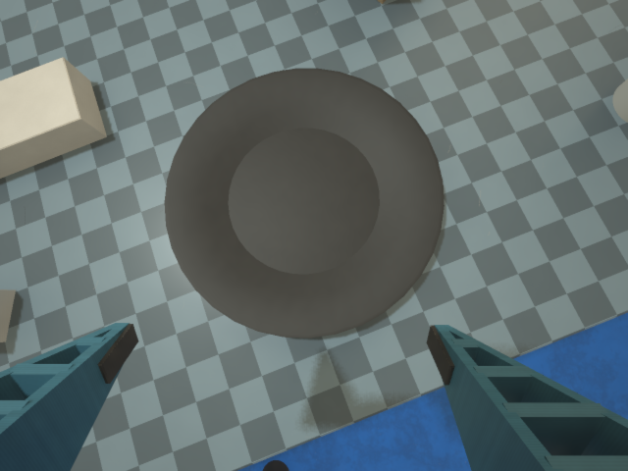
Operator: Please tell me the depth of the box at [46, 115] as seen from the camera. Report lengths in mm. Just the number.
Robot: 273
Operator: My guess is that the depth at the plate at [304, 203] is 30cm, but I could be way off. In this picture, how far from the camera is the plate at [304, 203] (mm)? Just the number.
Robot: 280
